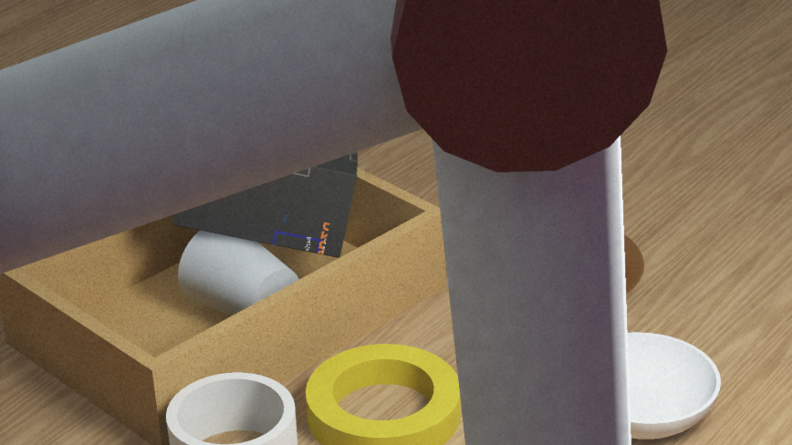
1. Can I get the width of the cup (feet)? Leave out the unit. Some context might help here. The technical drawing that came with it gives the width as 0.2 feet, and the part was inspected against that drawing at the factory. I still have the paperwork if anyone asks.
0.2
